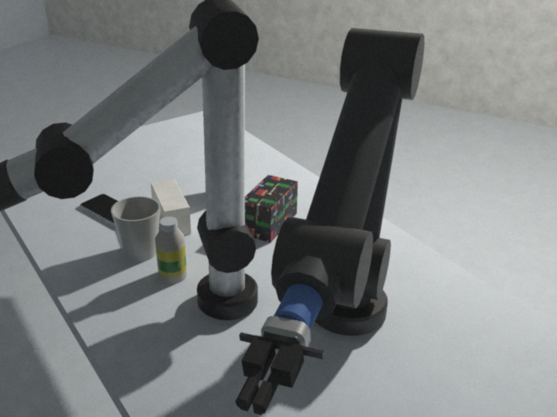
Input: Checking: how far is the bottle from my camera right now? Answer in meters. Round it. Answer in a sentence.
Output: The camera is 1.16 m from the bottle.
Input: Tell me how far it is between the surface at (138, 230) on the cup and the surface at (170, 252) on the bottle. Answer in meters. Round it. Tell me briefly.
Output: Roughly 0.09 m in a straight line.
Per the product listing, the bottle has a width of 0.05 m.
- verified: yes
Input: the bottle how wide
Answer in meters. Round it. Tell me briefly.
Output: 0.05 m wide.
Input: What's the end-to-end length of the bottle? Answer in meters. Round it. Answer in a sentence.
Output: It's 0.12 m long.
